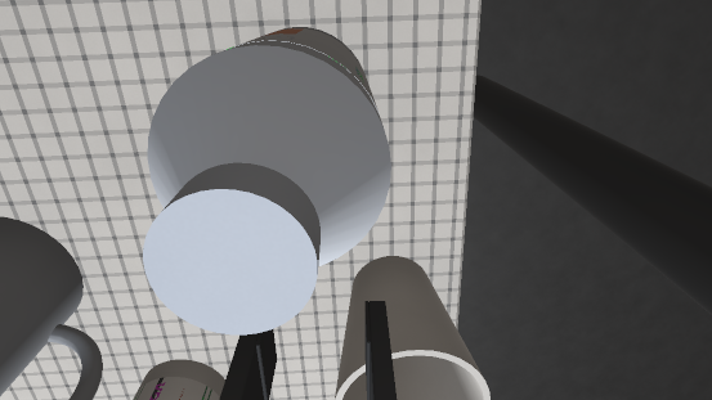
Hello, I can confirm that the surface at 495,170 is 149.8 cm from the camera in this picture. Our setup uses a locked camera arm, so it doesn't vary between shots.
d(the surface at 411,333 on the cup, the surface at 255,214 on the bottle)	17.1 cm
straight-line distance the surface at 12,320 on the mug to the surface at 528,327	183.5 cm
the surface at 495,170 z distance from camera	149.8 cm
